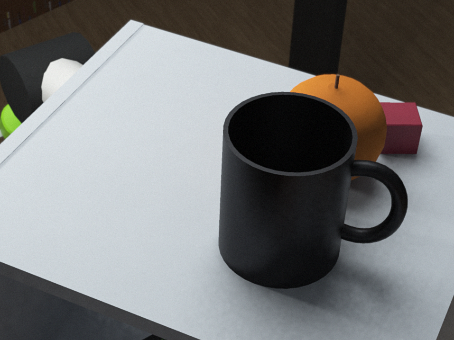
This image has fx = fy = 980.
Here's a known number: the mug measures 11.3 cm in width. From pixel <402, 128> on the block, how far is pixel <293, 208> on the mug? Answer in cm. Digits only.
16.8
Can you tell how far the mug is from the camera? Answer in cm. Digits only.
56.9
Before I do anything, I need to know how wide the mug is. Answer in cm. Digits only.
11.3
